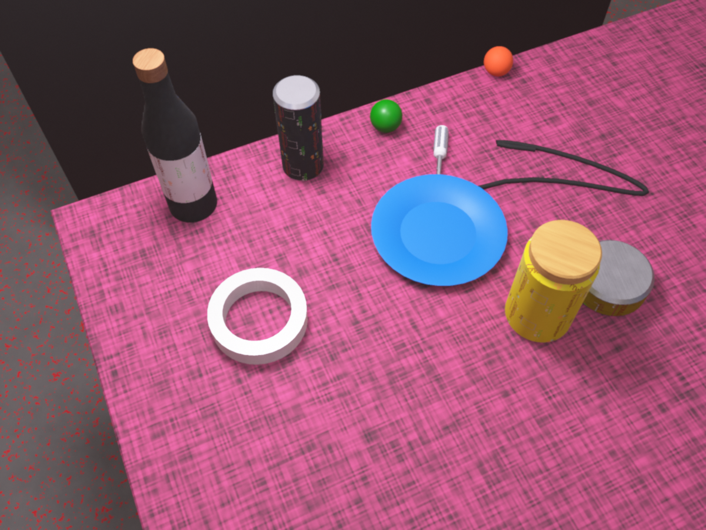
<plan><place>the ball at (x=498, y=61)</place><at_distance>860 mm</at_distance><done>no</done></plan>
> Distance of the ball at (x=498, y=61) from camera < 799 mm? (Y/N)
N
